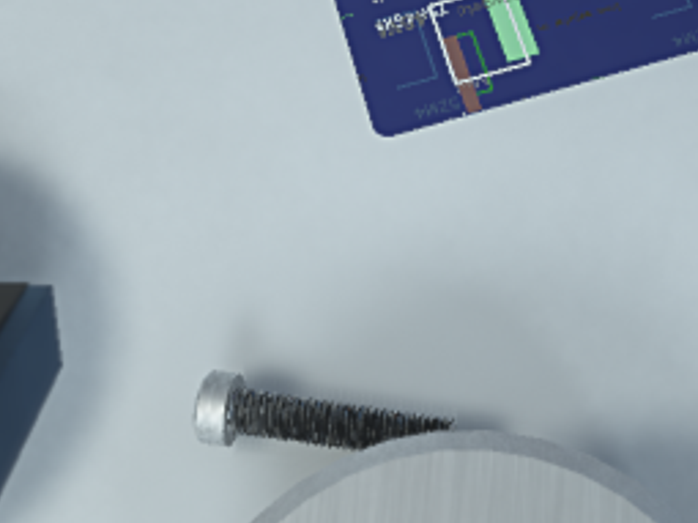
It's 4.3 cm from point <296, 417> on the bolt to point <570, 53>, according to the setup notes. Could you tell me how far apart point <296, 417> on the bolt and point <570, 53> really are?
4.3 cm
